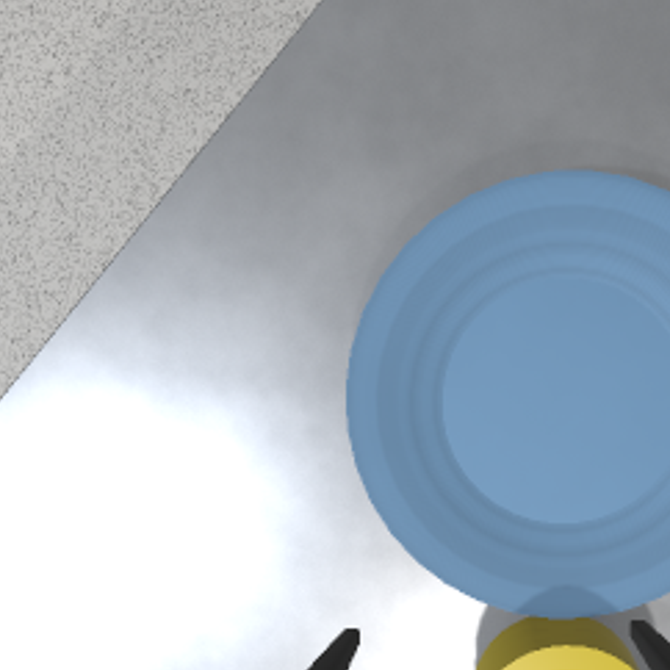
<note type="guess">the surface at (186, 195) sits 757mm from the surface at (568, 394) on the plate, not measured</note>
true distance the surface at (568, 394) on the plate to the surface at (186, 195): 248mm
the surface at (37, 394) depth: 420mm
